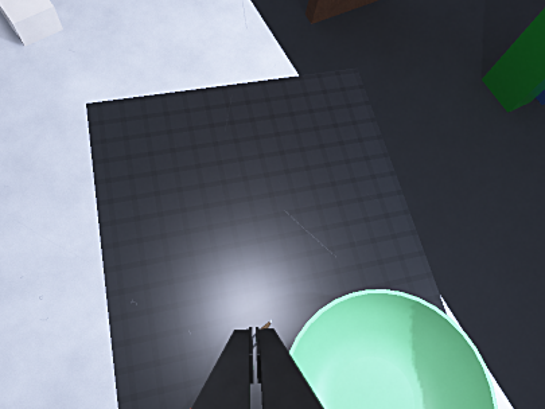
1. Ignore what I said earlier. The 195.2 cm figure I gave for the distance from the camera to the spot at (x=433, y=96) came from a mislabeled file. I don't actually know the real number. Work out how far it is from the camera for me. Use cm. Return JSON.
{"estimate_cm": 159.8}
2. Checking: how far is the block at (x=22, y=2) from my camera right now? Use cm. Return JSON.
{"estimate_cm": 45.6}
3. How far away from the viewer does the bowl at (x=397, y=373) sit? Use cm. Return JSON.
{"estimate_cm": 40.2}
